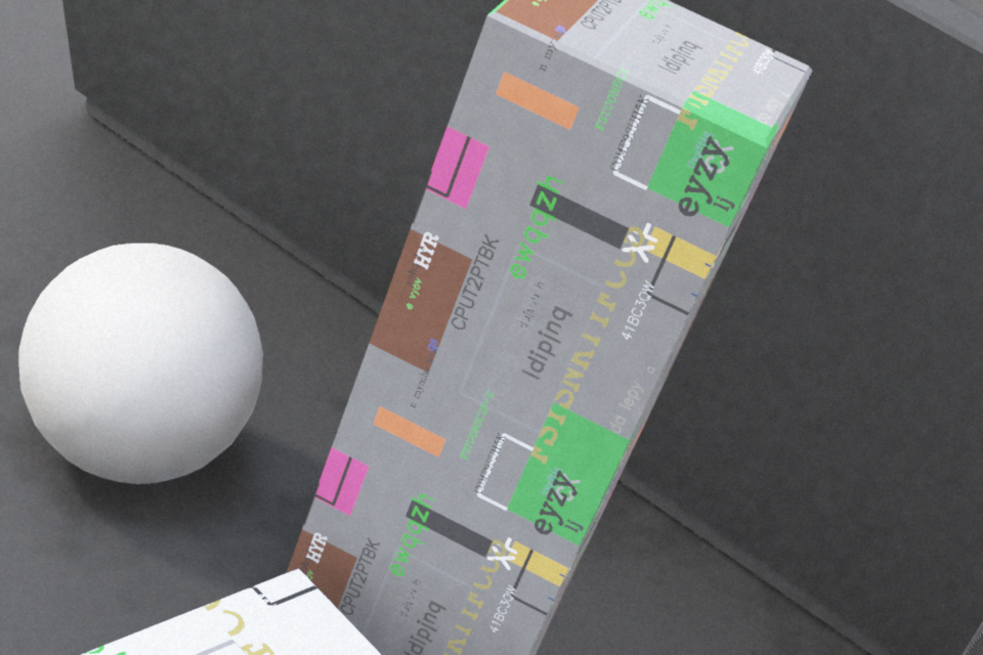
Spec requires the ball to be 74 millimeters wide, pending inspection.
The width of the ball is 55 millimeters.
